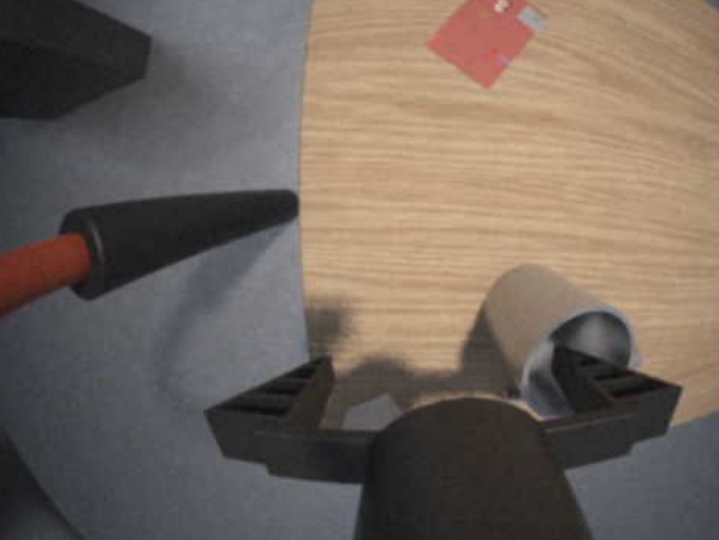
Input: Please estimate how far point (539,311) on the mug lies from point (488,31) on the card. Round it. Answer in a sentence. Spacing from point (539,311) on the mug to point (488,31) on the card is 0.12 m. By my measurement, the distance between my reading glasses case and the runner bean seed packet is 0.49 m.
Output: The 3D distance between point (539,311) on the mug and point (488,31) on the card comes to 0.12 m.
